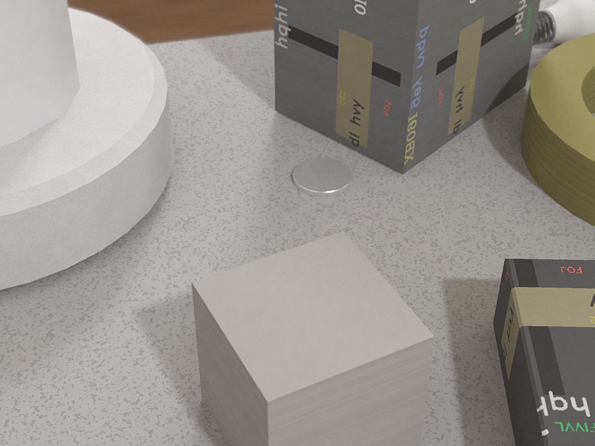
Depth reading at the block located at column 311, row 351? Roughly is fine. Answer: Depth: 22 cm.
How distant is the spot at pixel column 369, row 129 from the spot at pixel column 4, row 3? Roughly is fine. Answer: 13 cm or so.
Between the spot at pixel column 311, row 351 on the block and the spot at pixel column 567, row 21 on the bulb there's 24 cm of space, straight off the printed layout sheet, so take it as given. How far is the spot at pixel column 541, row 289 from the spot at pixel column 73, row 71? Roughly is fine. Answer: I get 16 cm.
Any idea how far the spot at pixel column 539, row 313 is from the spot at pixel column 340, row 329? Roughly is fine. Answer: 6 cm
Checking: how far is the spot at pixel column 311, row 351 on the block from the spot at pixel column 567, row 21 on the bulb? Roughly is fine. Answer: It comes to 24 cm.
